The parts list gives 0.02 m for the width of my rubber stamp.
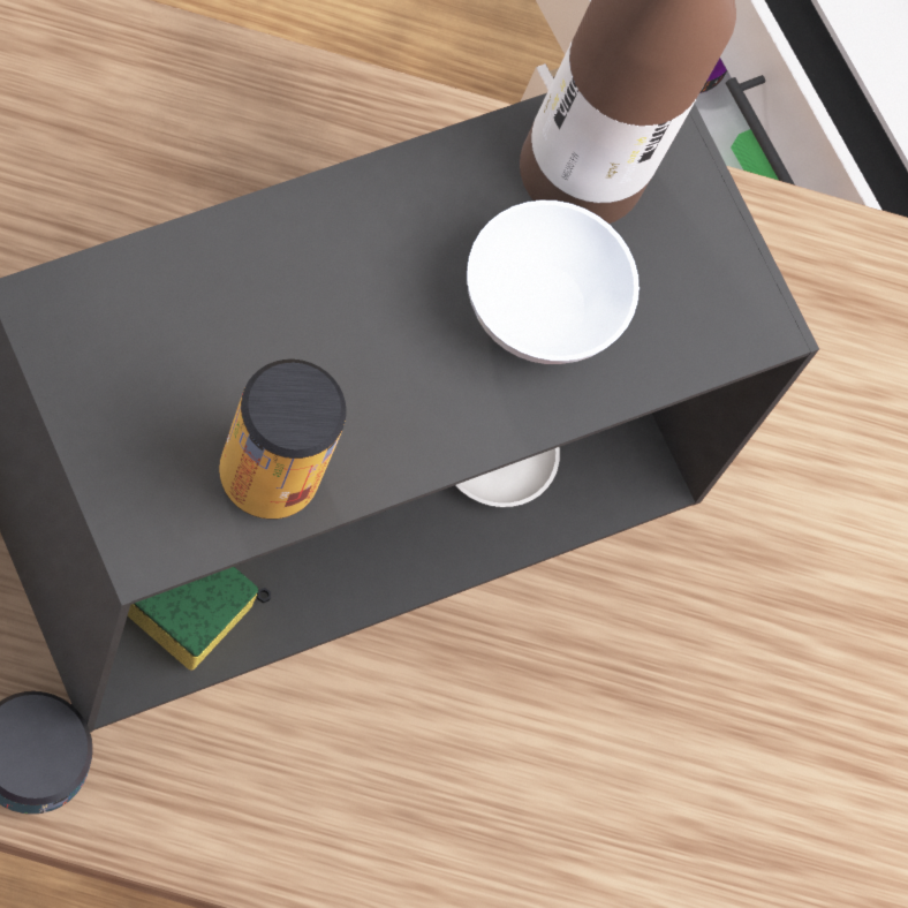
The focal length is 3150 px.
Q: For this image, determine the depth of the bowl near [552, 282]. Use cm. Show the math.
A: Actual span ≈ 11.2 cm
Endpoints: (468, 282), (637, 282)
Span in the image = 637 - 468 = 169 px
Distance from the camera = focal length × actual span / span in the image = 3150 × 11.2 / 169 = 208.8 cm
